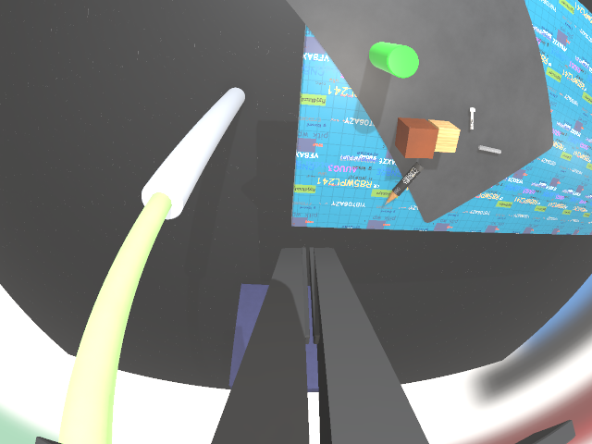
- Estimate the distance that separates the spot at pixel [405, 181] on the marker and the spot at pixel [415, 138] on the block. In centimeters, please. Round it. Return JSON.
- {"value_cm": 11}
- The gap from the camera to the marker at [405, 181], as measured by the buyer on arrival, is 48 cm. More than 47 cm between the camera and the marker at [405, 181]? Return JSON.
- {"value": true}
